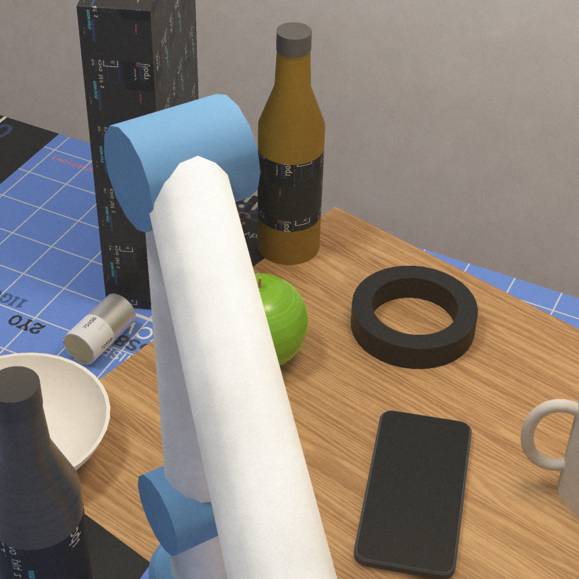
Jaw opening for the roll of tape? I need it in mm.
109
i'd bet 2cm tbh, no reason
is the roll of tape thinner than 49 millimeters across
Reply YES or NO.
NO
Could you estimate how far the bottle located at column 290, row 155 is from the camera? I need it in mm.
1079
